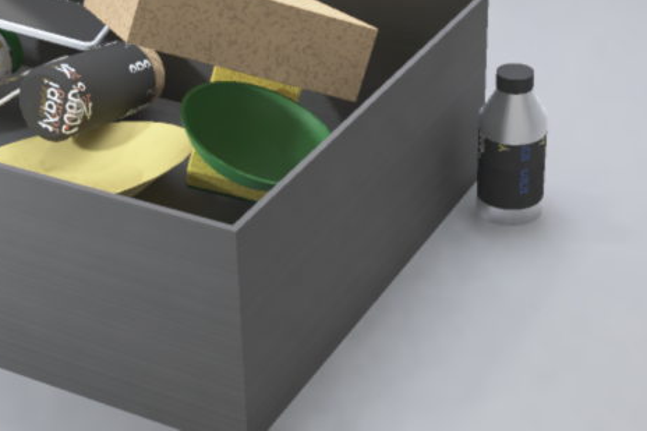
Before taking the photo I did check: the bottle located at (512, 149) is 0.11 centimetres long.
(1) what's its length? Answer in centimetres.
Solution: Roughly 13.3 centimetres. The 0.11 centimetres figure must have the wrong number or unit.
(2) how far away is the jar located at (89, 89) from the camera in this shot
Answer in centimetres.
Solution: 123.7 centimetres.
